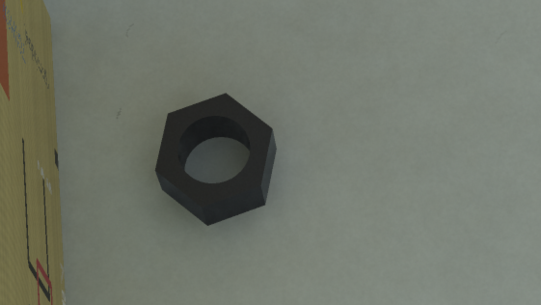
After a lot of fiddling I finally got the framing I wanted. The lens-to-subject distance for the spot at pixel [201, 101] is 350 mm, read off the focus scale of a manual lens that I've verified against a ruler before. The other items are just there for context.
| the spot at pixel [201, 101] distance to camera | 350 mm |
